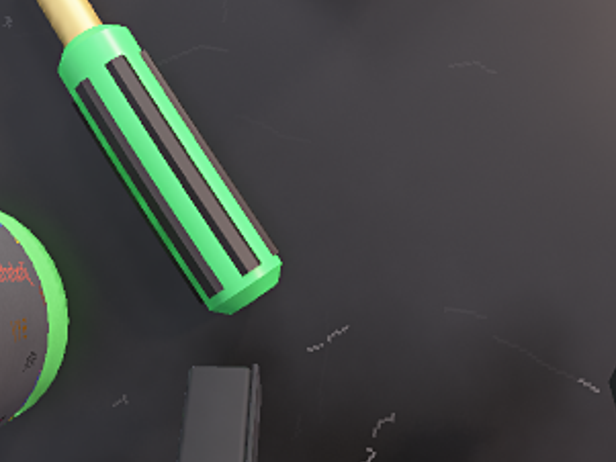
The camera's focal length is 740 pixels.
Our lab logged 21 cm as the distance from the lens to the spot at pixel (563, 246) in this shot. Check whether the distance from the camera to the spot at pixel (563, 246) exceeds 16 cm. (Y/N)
Y
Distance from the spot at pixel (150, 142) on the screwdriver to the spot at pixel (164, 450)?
Approximately 8.8 cm
